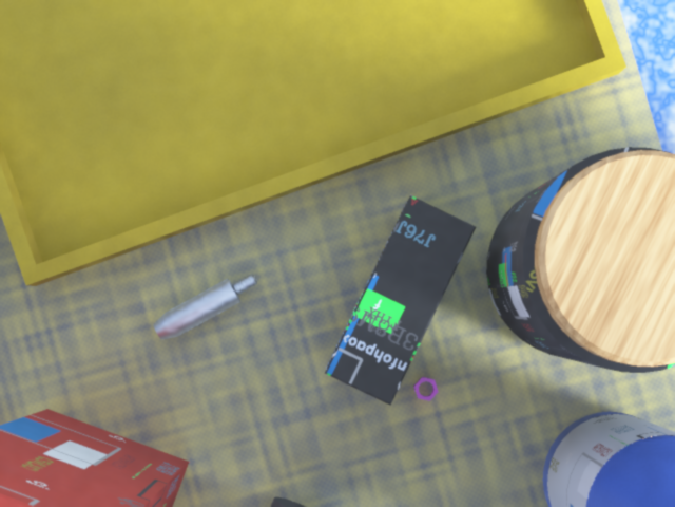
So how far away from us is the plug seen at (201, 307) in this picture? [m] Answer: 0.599 metres
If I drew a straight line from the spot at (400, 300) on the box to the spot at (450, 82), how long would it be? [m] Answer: 0.125 metres
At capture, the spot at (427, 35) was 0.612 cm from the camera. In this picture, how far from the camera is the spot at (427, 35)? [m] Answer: I think there's been a mix-up: it looks like 0.612 metres, not 0.612 cm.
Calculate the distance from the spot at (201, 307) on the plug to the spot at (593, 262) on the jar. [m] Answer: 0.205 metres
